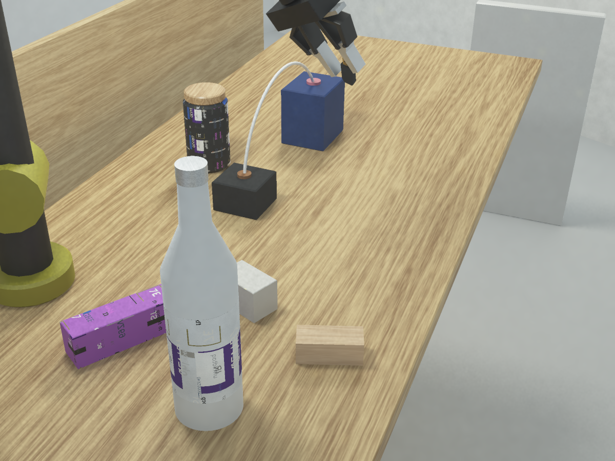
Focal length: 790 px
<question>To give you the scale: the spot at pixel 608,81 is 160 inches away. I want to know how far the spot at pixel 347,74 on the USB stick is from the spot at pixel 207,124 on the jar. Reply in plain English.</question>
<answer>I get 18 inches.</answer>
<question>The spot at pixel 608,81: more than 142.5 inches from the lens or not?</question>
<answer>yes</answer>
